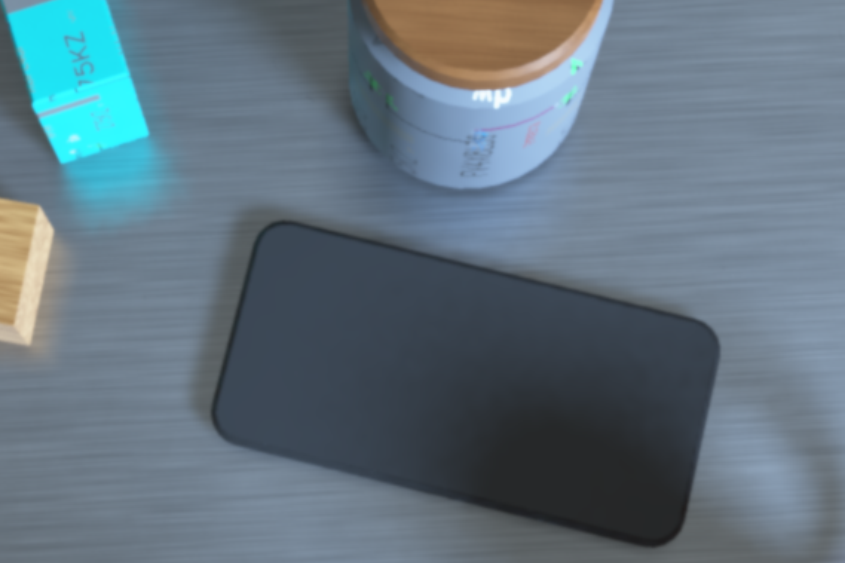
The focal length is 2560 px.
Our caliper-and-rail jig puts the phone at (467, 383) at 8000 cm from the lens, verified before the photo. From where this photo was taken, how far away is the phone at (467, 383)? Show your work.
8000 cm can't be right, so I'll go by the picture.
Actual size ≈ 7.0 cm
Opposite edges: (440, 495), (495, 271)
Apparent size = √((495 − 440)² + (495 − 271)²) = 231 px
Distance = focal length × actual size ÷ apparent size = 2560 × 7.0 ÷ 231 = 77.6 cm
